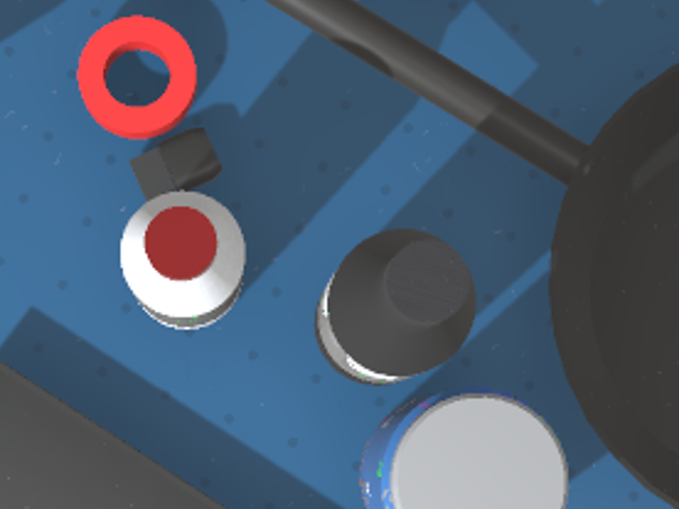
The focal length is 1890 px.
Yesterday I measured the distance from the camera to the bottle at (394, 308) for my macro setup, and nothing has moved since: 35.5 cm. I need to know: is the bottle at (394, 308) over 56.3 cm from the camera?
no
